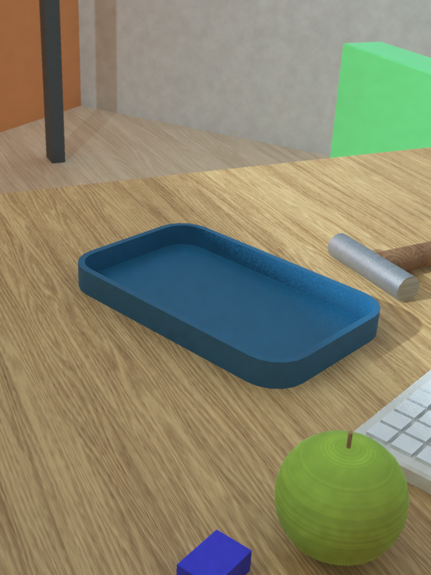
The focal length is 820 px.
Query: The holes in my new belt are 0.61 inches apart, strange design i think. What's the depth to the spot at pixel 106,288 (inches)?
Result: ~28.7 inches
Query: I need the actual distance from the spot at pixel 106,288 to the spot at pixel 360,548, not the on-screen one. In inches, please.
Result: ~14.4 inches
